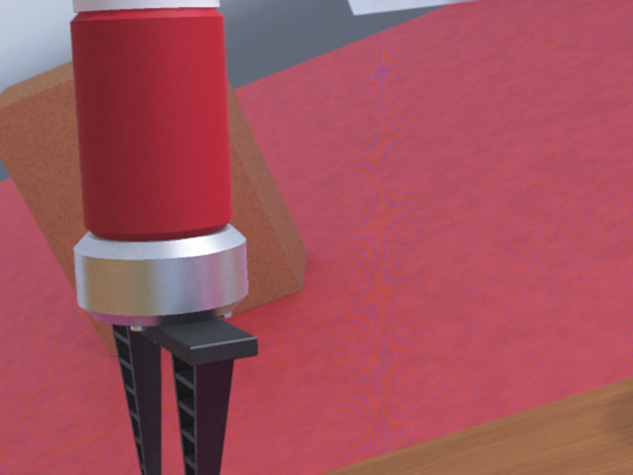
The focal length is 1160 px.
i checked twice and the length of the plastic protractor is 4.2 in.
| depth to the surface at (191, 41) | 14.1 in |
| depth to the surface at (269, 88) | 198.3 in |
